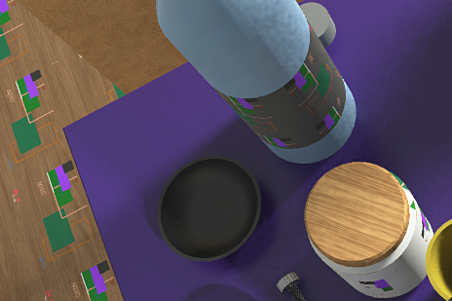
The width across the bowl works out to 93 millimeters.
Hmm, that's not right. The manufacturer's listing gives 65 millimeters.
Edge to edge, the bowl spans 65 millimeters.
